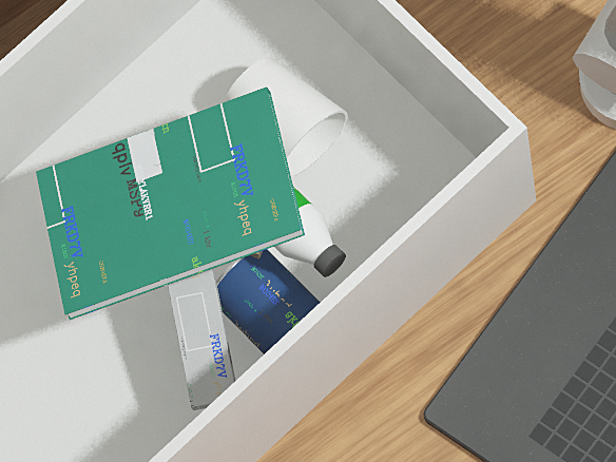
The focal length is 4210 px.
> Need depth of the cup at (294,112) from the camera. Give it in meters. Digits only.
4.09
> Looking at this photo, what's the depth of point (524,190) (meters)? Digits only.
4.07
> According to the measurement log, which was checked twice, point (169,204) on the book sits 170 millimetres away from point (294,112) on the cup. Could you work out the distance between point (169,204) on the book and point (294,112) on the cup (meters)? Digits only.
0.17
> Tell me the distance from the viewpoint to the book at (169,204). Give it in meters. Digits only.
3.97
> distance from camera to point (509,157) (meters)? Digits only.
3.92
